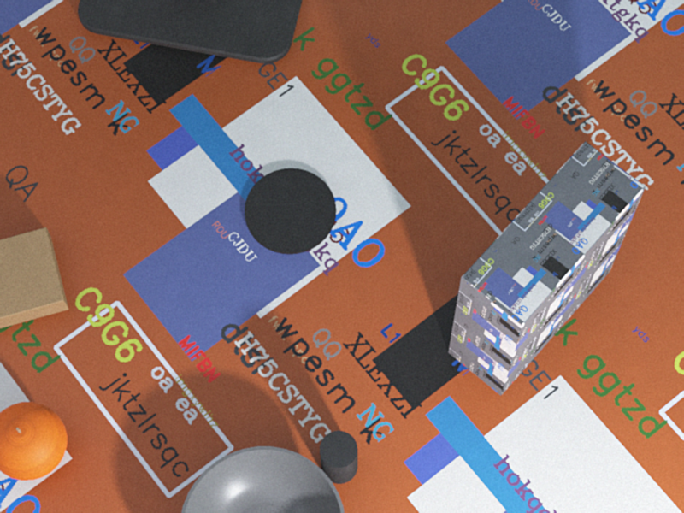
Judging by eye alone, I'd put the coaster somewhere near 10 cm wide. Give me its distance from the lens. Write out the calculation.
True size ≈ 8.7 cm
Opposite edges: (244, 211), (335, 211)
Apparent size = 335 - 244 = 91 px
Focal length ≈ 1550 px
Depth = focal length · true size / apparent size = 1550 · 8.7 / 91 = 148.2 cm
